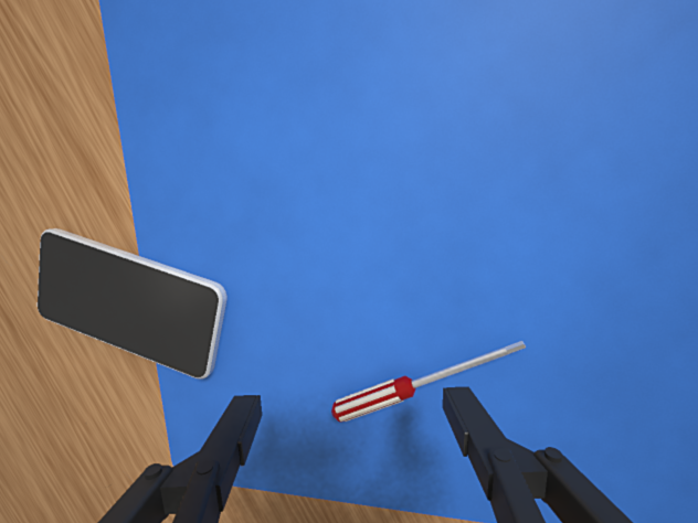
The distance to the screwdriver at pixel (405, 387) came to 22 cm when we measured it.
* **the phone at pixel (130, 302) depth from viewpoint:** 26.2 cm
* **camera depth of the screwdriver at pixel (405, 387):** 22 cm
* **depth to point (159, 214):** 25.3 cm
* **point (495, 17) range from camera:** 18.6 cm
